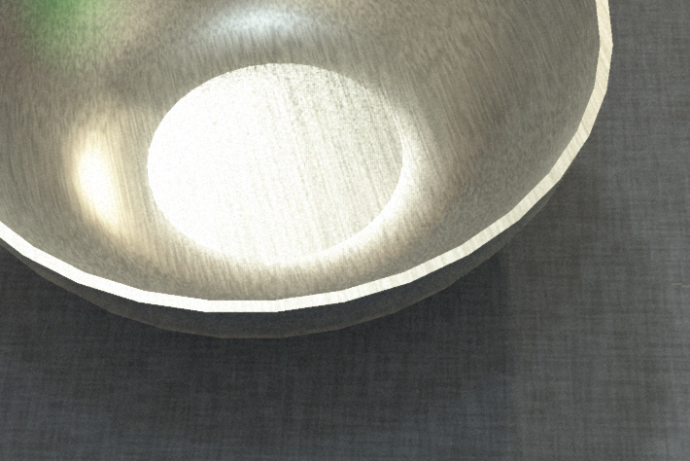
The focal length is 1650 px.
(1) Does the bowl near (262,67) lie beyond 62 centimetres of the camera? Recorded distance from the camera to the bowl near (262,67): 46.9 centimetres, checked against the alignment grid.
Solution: no
